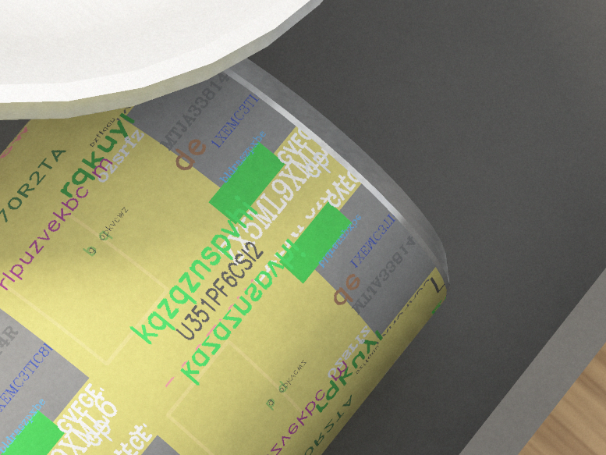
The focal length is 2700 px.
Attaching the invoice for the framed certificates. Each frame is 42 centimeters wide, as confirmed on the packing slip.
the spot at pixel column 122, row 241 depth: 42 centimeters
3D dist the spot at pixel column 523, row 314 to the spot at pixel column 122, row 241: 10 centimeters
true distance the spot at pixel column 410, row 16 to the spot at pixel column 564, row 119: 3 centimeters
